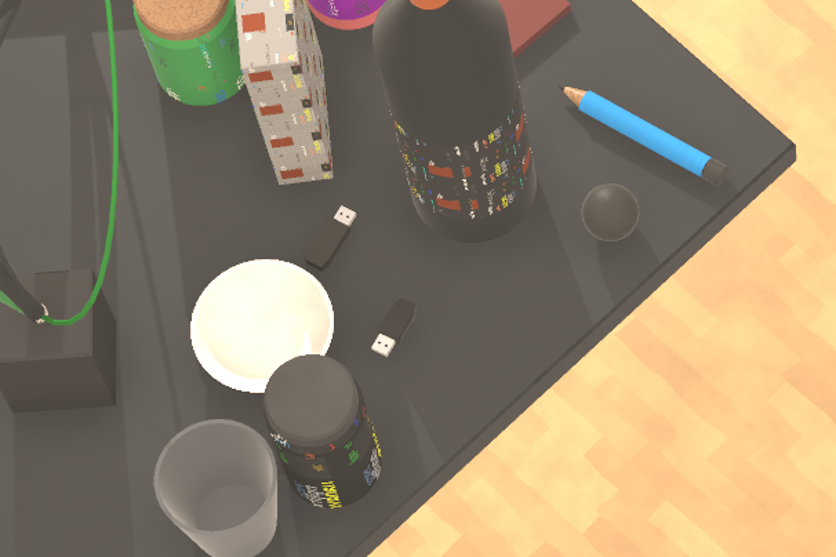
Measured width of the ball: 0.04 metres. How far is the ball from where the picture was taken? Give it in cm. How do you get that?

Physical size = 4.0 cm, as given
Edge pixels: (582, 212), (638, 212)
Size in the image = 638 - 582 = 56 px
Focal length ~ 3970 px
Depth = focal length * physical size / size in the image = 3970 * 4.0 / 56 = 283.6 cm
